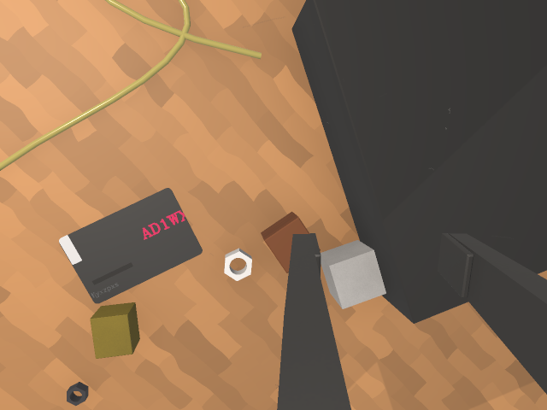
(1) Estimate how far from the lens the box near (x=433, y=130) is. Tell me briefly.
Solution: Somewhere near 0.225 m.
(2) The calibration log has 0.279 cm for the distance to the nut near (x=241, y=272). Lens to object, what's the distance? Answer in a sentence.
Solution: I think there's been a mix-up: it looks like 0.279 m, not 0.279 cm.
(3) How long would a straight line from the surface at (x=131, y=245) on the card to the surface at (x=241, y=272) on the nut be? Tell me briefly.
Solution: 0.081 m or so.
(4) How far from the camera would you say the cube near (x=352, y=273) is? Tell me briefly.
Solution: Close to 0.262 m.
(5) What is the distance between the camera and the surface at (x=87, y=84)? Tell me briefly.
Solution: Somewhere near 0.258 m.
